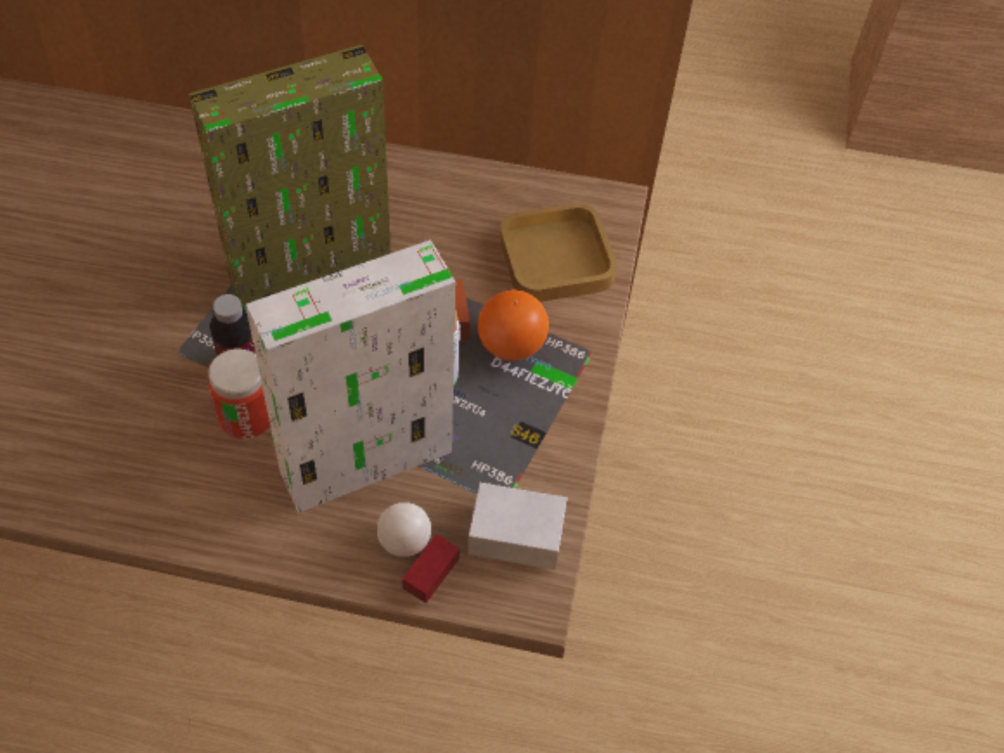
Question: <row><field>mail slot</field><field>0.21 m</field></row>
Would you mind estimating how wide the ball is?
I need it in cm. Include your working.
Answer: Depth ≈ 127.3 cm
Endpoints: (385, 548), (422, 511)
Apparent size = √((422 - 385)² + (548 - 511)²) = 52 px
Focal length ≈ 1240 px
Physical size = depth · apparent size / focal length = 127.3 · 52 / 1240 = 5.3 cm
